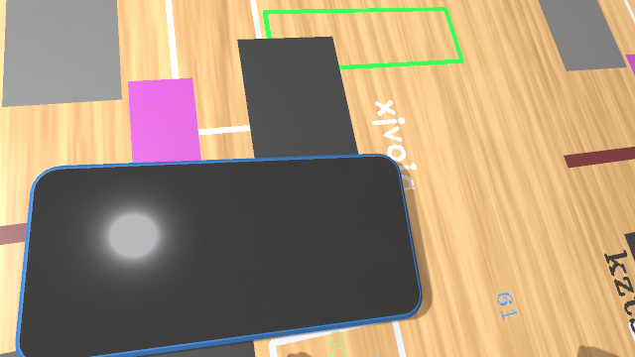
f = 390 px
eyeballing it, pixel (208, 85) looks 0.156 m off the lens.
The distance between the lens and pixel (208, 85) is 0.173 m.
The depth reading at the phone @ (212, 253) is 0.144 m.
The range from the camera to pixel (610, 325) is 0.176 m.
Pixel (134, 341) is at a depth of 0.131 m.
